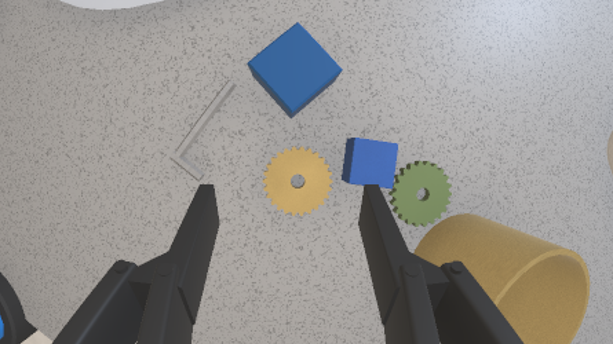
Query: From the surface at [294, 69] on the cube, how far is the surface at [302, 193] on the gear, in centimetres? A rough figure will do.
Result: Looks like 7 cm.
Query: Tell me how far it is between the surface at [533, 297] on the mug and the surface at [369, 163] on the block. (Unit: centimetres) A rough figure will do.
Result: roughly 15 cm
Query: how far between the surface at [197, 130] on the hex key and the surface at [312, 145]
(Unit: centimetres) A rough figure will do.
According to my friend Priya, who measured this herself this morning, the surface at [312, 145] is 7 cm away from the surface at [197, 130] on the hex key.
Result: From what you told me, 7 cm.
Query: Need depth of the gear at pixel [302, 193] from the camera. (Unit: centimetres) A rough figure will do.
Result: That's 19 cm.
